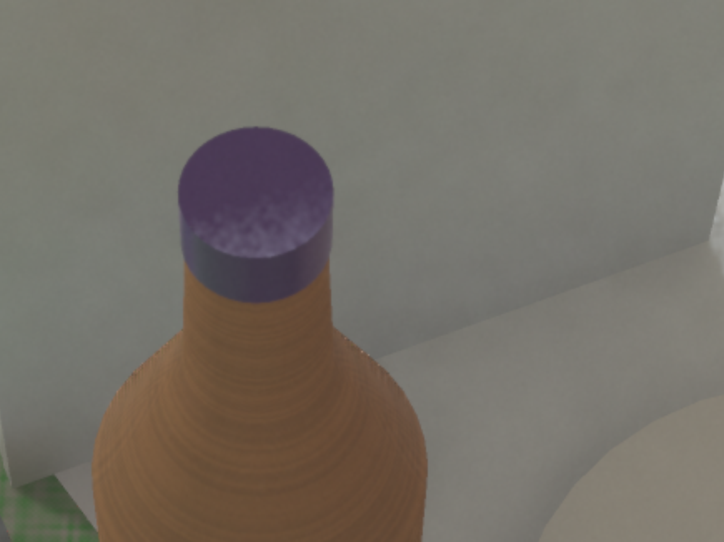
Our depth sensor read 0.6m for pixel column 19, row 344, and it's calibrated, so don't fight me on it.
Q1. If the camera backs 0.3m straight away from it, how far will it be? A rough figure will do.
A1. Going by the figure you gave, it's 0.9m.

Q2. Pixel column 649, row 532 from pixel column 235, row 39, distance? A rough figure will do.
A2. 0.17m

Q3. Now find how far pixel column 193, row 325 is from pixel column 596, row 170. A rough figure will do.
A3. 0.21m

